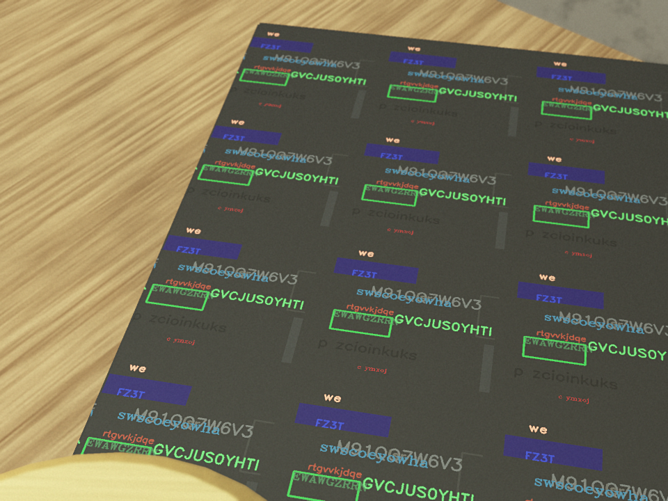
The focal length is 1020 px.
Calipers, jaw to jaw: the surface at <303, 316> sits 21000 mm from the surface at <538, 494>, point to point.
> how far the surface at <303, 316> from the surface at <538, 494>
It looks closer to 82 mm, so I'd double-check that 21000 mm.
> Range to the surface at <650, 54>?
680 mm
